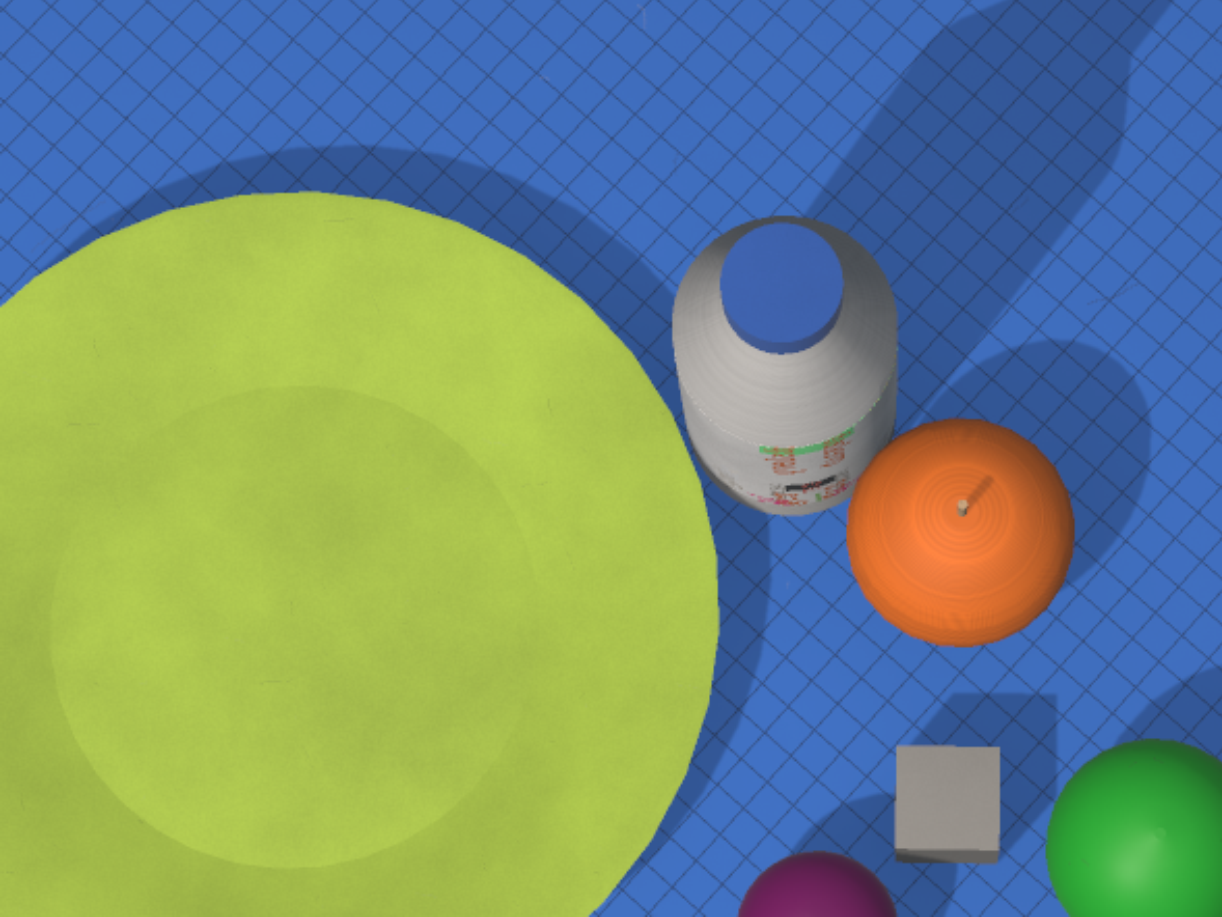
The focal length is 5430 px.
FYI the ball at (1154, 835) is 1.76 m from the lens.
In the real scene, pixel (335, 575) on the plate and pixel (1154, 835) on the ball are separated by 0.3 m, point to point.
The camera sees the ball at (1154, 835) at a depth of 1.76 m.
